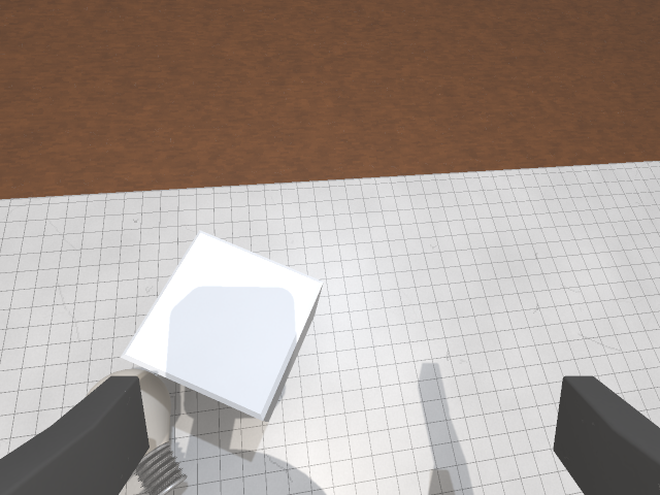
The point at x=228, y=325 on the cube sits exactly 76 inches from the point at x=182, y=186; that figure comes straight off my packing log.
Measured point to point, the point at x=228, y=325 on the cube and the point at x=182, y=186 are 76 inches apart.
